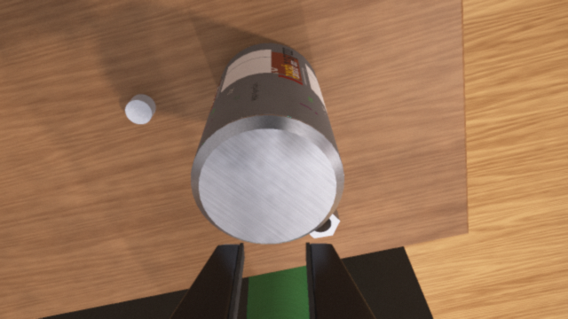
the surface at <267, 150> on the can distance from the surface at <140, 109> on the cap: 14.3 cm
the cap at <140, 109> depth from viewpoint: 27.3 cm
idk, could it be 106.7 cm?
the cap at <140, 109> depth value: 27.3 cm
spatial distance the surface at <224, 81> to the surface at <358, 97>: 10.3 cm
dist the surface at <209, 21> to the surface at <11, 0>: 11.8 cm
